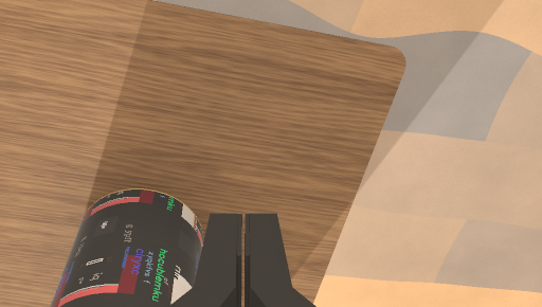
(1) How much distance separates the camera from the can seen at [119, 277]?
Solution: 21.2 centimeters.
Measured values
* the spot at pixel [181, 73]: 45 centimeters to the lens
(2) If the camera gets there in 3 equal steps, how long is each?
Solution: 15 centimeters.
